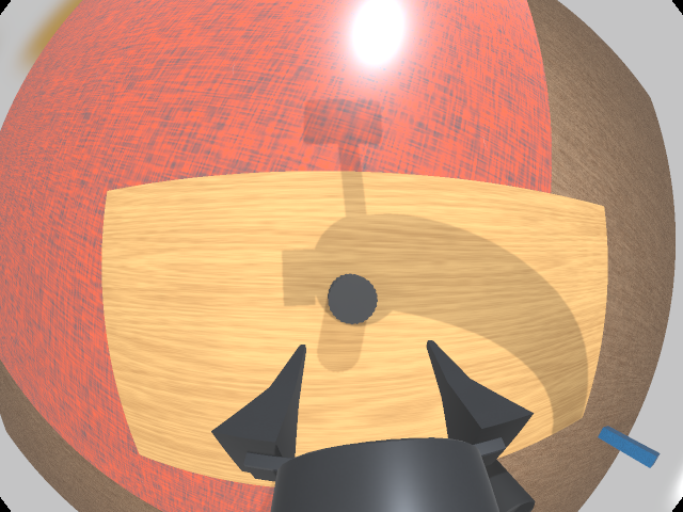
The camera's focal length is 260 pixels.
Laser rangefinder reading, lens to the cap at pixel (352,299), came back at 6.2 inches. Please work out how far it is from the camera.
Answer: 6.2 inches
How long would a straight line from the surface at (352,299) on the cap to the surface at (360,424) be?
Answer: 4.4 inches
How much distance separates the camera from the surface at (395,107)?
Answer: 7.5 inches
